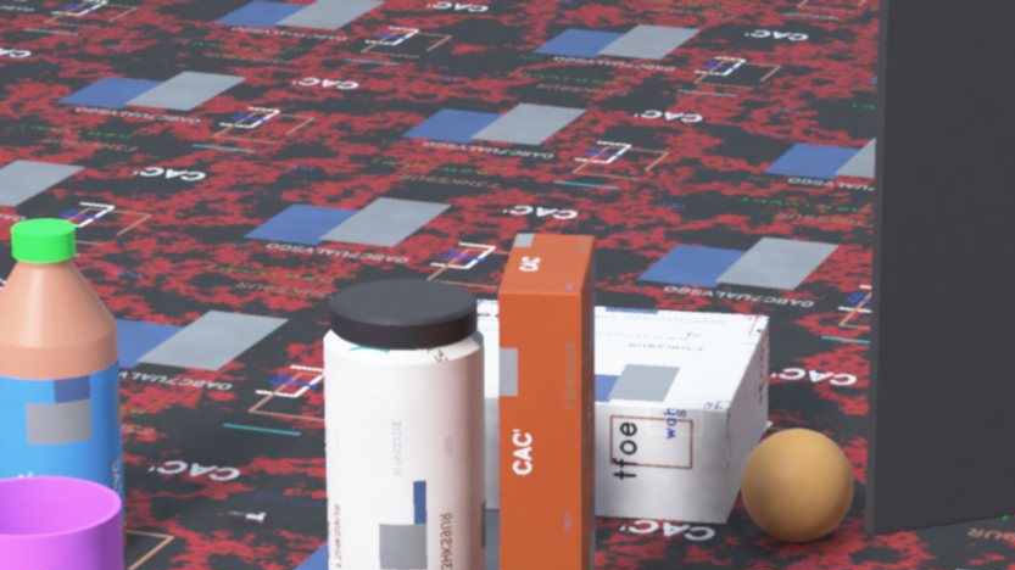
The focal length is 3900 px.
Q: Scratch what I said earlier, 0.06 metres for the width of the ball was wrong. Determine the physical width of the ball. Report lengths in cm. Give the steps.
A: Distance ≈ 194.5 cm
Edges: (747, 510), (848, 460)
Apparent size = √((848 − 747)² + (510 − 460)²) = 113 px
Real size = distance × apparent size ÷ focal length = 194.5 × 113 ÷ 3900 = 5.6 cm
